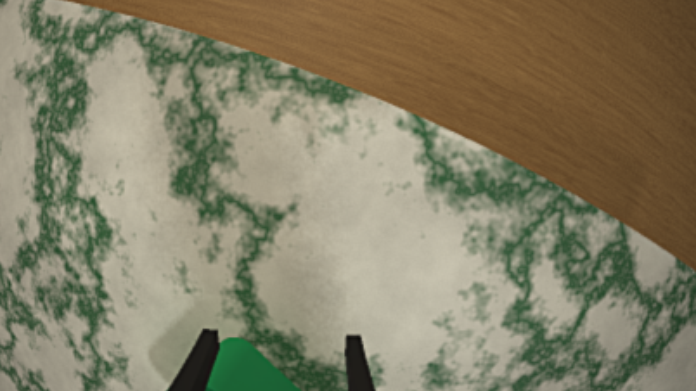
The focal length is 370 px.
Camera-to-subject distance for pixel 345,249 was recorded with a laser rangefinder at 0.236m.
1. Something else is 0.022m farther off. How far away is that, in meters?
0.258m
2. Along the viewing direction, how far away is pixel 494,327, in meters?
about 0.234m
